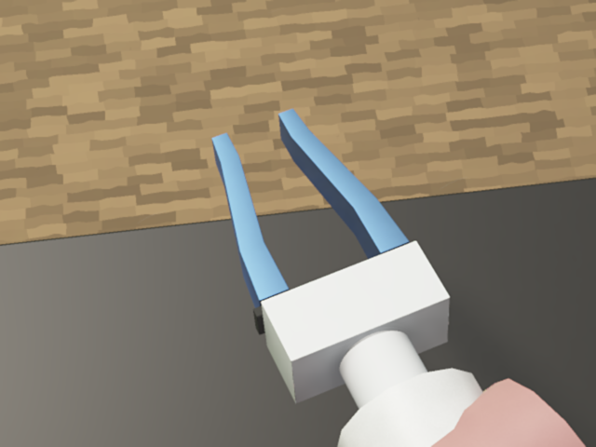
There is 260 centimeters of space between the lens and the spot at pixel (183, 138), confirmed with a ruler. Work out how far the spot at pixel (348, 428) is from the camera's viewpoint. The spot at pixel (348, 428) has a depth from the camera of 100.6 centimeters.
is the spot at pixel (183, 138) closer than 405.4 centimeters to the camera yep
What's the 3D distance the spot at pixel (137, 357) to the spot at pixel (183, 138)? Measured in 3D, the distance from the spot at pixel (137, 357) to the spot at pixel (183, 138) is 123.5 centimeters.
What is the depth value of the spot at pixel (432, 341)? Along the camera's viewing axis, the spot at pixel (432, 341) is 109.7 centimeters out.
